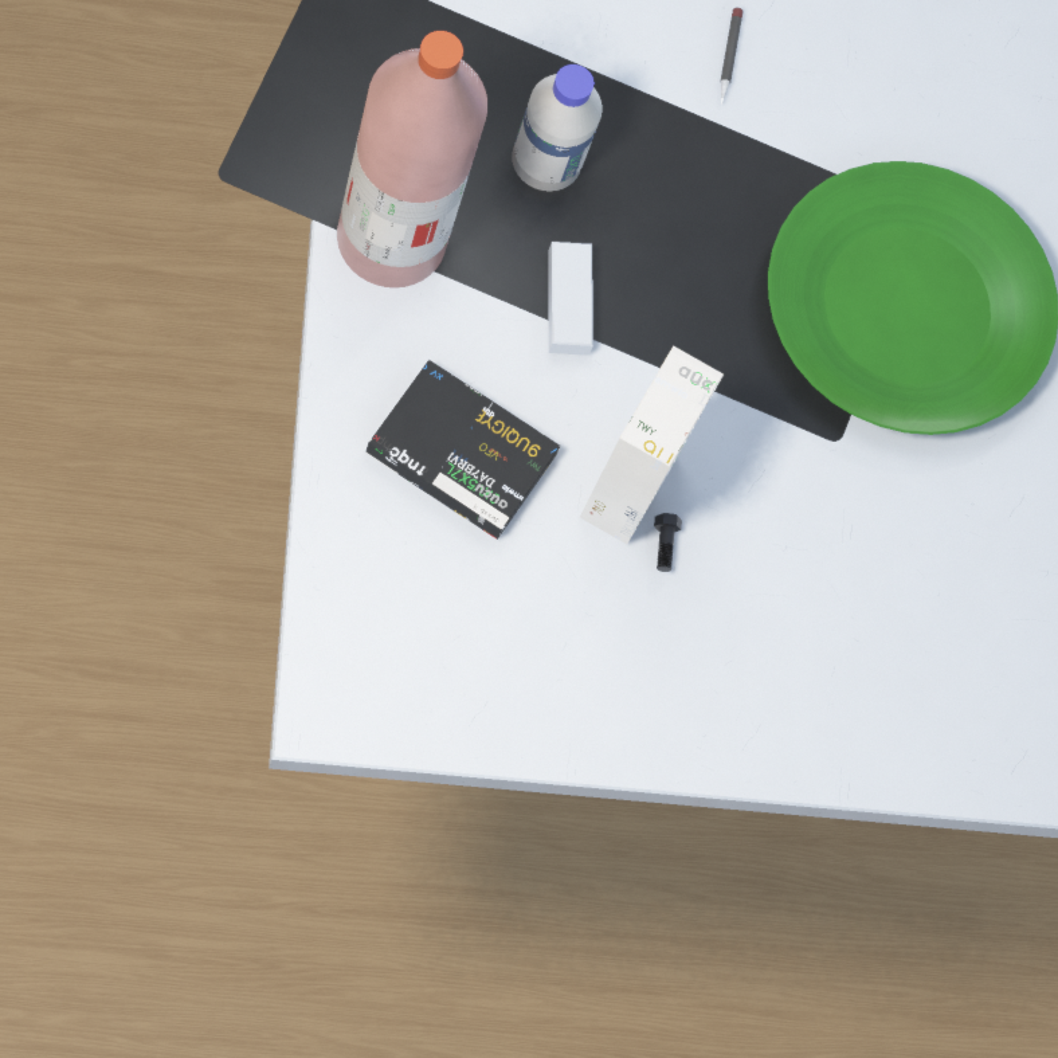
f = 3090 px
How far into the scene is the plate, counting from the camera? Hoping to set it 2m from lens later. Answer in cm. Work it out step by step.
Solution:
Real size ≈ 23.7 cm
Edges: (786, 221), (1040, 374)
Size in pixels = √((1040 - 786)² + (374 - 221)²) = 297 px
Distance from the camera = focal length × real size / size in pixels = 3090 × 23.7 / 297 = 246.6 cm
